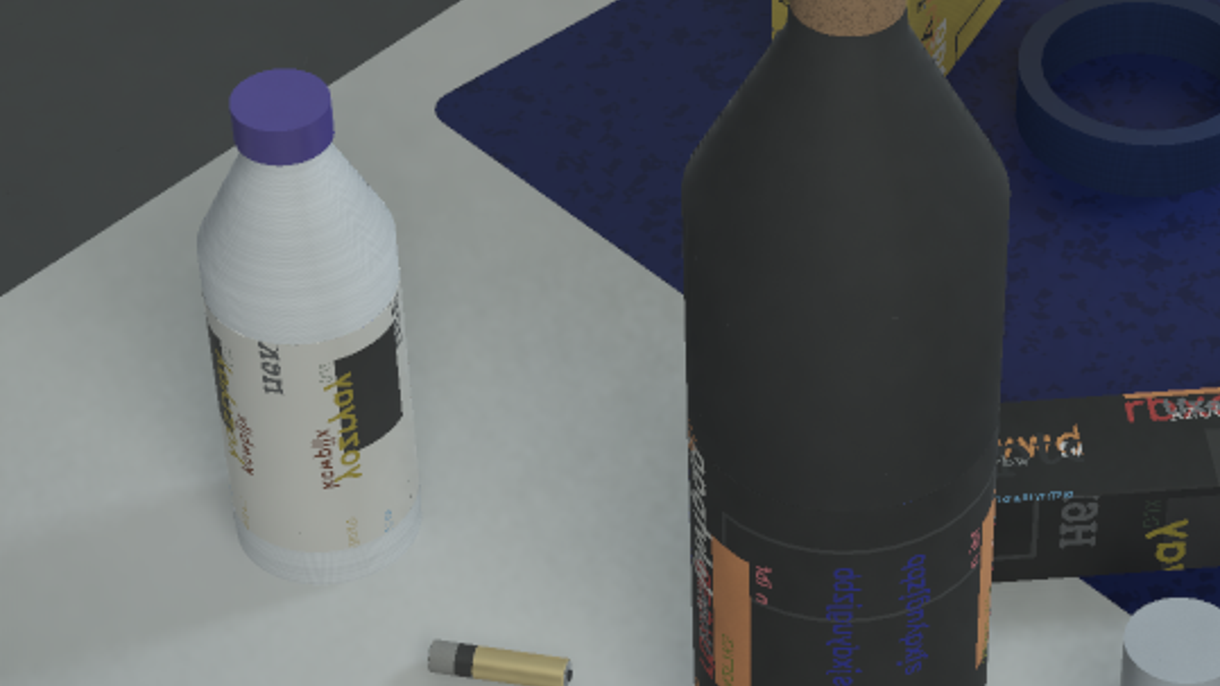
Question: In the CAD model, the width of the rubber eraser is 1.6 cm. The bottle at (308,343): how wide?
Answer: Close to 5.9 cm.

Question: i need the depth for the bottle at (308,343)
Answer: 117.4 cm.

